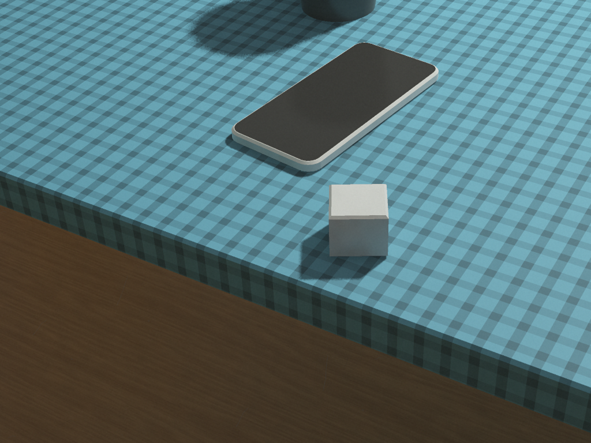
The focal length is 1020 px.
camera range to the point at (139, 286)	1566 millimetres
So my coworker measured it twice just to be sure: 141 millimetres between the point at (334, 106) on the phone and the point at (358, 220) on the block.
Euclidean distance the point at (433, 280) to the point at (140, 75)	283 millimetres
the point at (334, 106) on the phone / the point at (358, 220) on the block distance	141 millimetres
